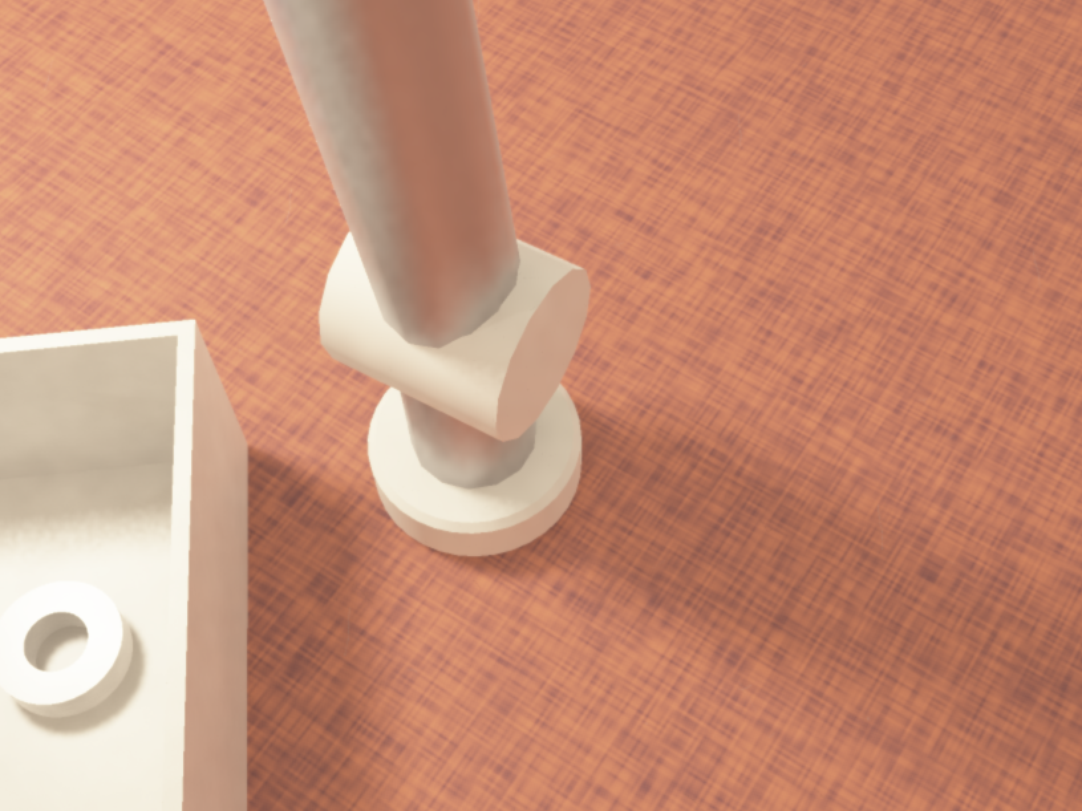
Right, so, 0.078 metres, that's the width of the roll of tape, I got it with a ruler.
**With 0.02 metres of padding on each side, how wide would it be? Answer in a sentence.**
That comes to 0.118 metres.

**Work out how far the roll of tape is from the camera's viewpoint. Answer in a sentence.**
Along the camera's viewing axis, the roll of tape is 0.865 metres out.

